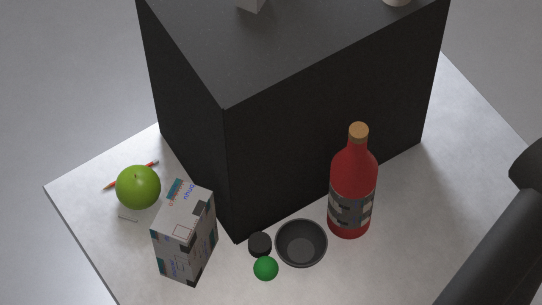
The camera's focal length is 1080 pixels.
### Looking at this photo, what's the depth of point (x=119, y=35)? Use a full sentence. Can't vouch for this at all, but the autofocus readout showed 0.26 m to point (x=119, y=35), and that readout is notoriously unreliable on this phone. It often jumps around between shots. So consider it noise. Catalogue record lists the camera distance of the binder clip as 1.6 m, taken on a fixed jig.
The depth of point (x=119, y=35) is 2.94 m.

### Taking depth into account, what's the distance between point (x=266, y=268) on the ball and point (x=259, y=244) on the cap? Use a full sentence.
The distance from point (x=266, y=268) on the ball to point (x=259, y=244) on the cap is 0.06 m.

